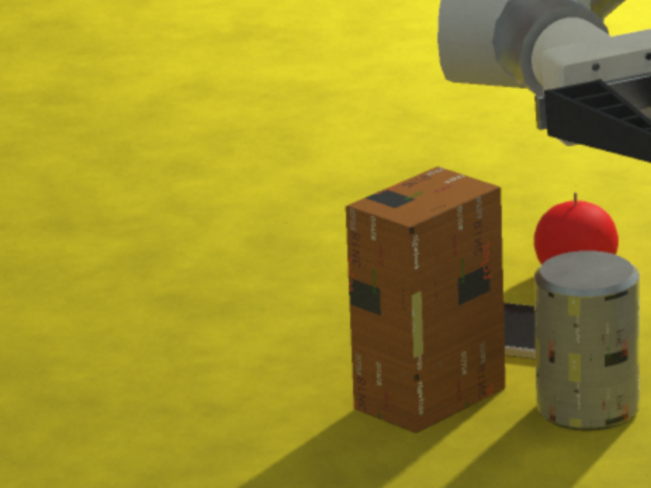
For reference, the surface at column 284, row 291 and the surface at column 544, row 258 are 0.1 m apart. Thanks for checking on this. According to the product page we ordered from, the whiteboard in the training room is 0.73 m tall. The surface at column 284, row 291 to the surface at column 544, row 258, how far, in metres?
0.1 m, as you mentioned.

